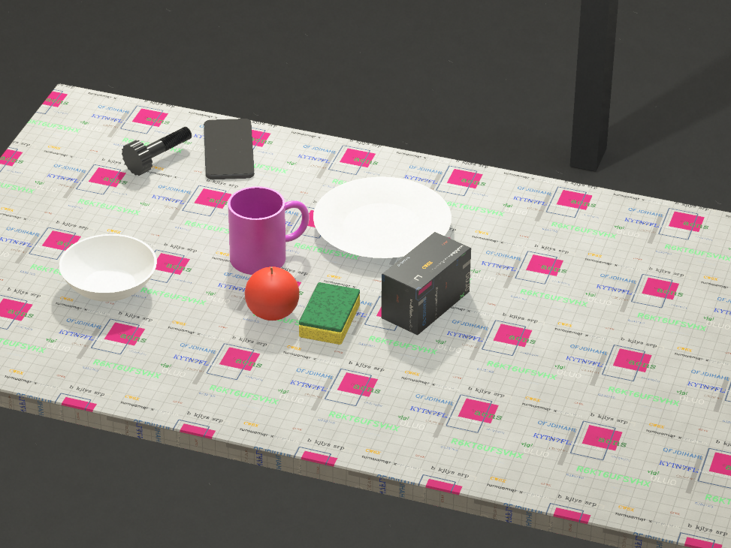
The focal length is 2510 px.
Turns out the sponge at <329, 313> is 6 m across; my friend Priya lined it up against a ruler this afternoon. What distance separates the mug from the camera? 333 cm, roughly.
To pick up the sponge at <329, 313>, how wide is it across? It looks closer to 6 cm, so I'd double-check that 6 m.
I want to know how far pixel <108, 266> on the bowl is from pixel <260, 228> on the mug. Estimated: 22 cm.
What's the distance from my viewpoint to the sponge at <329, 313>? 327 cm.
